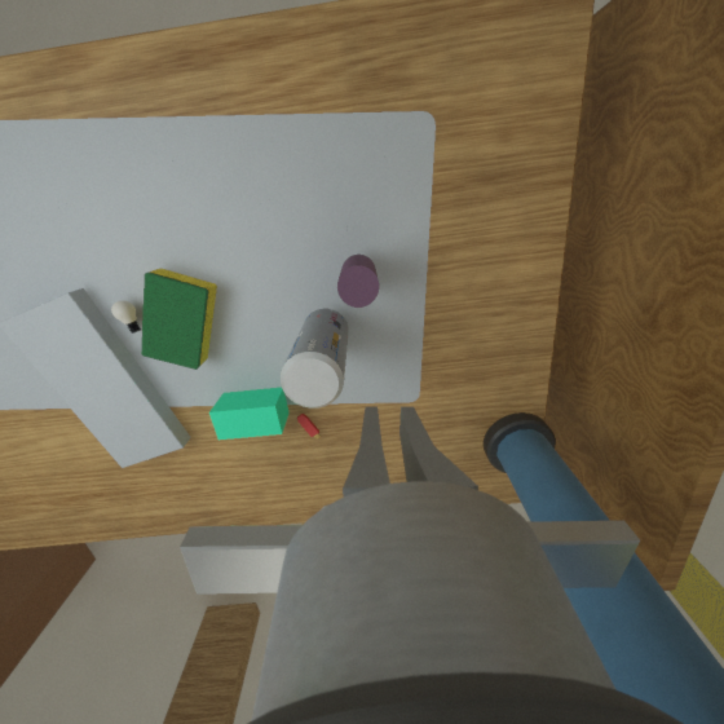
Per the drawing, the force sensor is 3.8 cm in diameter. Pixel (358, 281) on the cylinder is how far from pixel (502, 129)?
19.9 cm

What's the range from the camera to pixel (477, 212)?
35.4 cm

